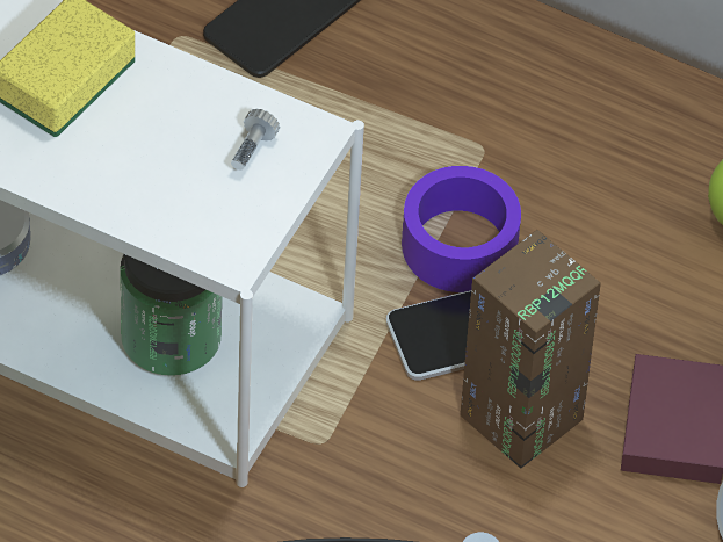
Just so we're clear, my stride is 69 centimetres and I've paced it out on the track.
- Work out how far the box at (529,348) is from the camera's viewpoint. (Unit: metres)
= 3.76
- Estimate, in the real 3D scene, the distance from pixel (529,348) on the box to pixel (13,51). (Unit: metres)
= 0.48
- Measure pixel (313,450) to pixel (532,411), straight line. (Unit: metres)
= 0.19
